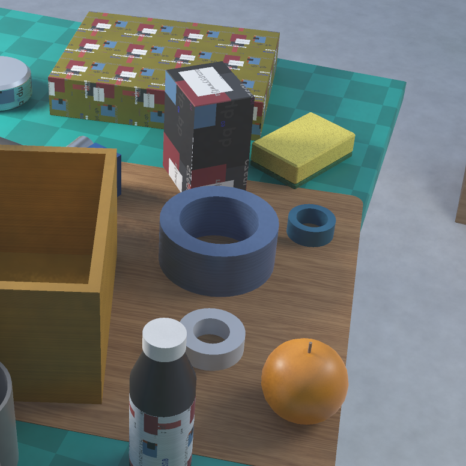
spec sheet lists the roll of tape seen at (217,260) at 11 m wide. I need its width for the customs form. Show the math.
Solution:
11 m can't be right, so I'll go by the picture.
Depth: about 91.1 cm
Endpoints: (159, 237), (276, 245)
Apparent size = sqrt((276 - 159)^2 + (245 - 237)^2) = 117 px
Focal length: about 980 px
True size = depth * apparent size / focal length = 91.1 * 117 / 980 = 10.9 cm
